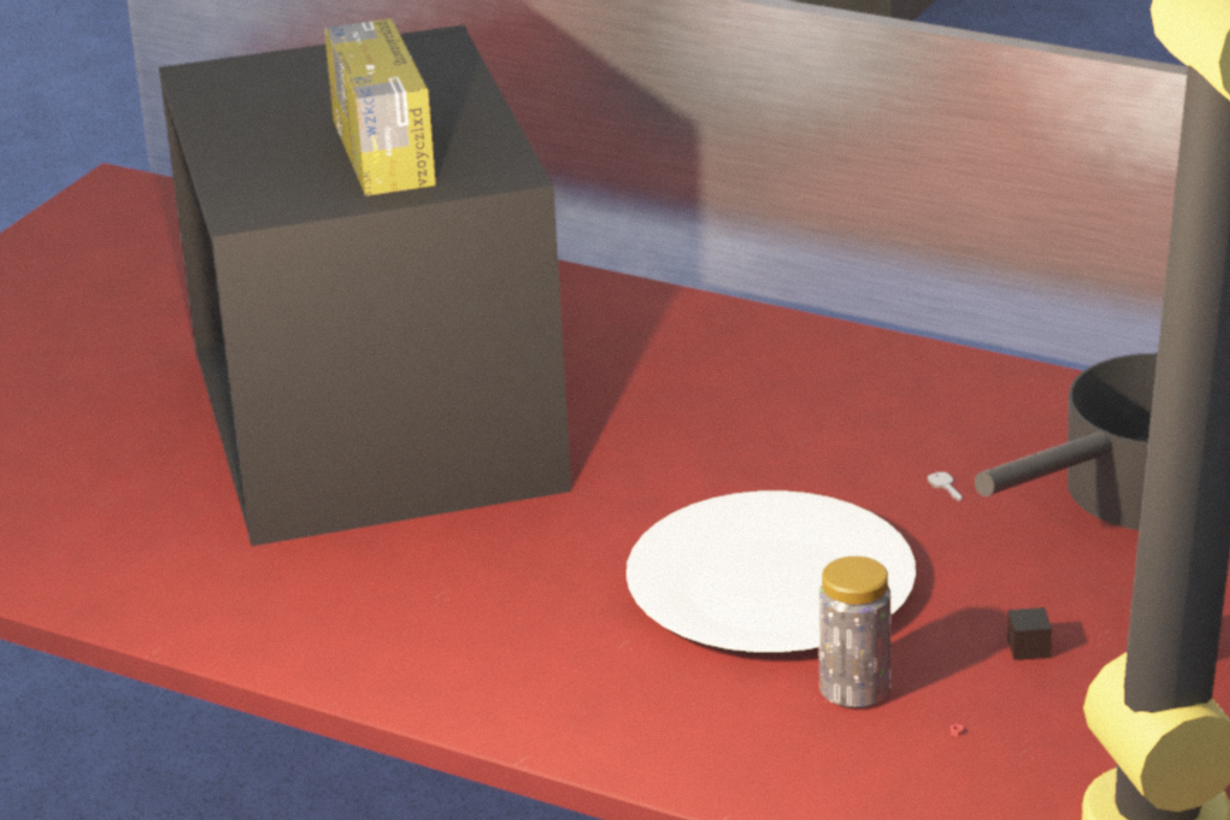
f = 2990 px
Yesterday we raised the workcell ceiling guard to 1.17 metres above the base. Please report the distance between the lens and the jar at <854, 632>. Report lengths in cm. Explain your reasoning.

Physical span: about 5.9 cm
Edges: (819, 631), (890, 631)
Span in the image = 890 - 819 = 71 px
Distance from the camera = focal length * physical span / span in the image = 2990 * 5.9 / 71 = 248.5 cm
